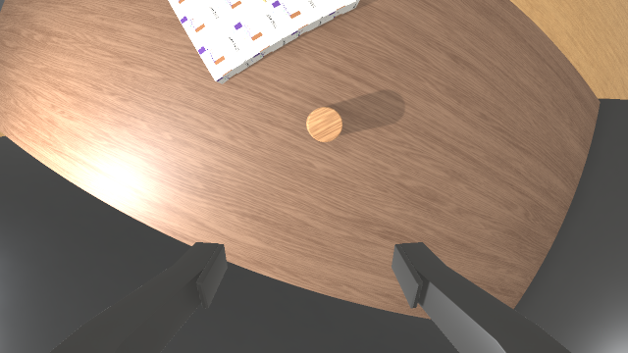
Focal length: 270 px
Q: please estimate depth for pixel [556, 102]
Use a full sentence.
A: The range from the camera to pixel [556, 102] is 410 millimetres.
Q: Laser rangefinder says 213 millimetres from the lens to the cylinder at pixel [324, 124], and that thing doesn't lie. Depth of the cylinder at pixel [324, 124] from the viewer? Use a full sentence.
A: Measured from the camera, the cylinder at pixel [324, 124] is 213 millimetres away.
